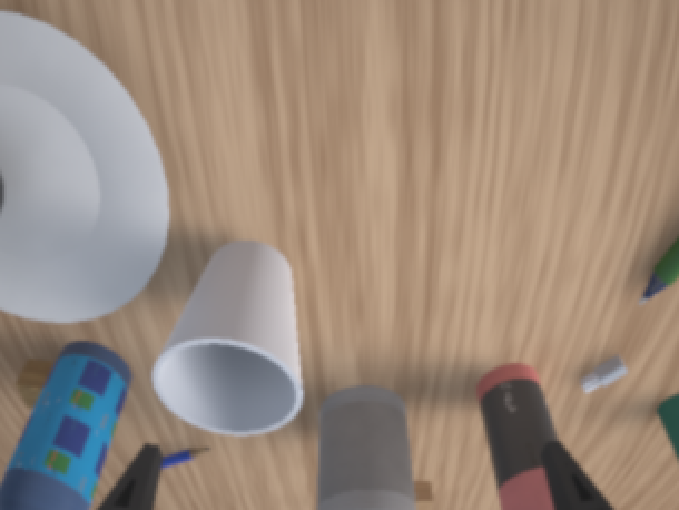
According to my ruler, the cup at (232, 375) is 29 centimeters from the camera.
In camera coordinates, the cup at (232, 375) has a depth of 29 centimeters.
